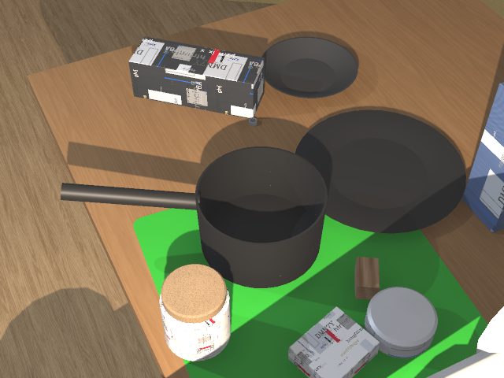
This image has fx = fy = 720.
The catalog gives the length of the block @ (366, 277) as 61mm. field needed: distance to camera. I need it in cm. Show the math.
Real size = 6.1 cm (given)
Edges: (366, 257), (366, 298)
Apparent size = 298 − 257 = 41 px
Distance = focal length × real size ÷ apparent size = 720 × 6.1 ÷ 41 = 107.1 cm
